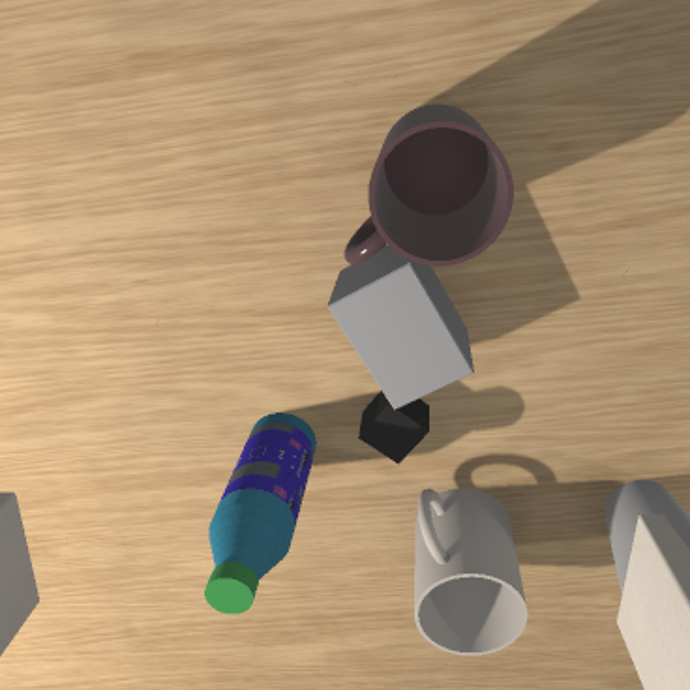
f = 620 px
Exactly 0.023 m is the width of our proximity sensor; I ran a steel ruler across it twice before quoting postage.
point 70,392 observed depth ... 0.54 m
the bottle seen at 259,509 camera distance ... 0.422 m
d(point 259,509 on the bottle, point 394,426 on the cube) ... 0.117 m
